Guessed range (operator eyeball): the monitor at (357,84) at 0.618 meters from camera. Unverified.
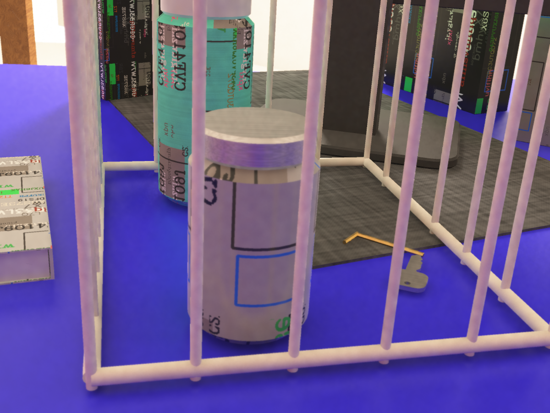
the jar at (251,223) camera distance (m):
0.313
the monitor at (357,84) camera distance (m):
0.665
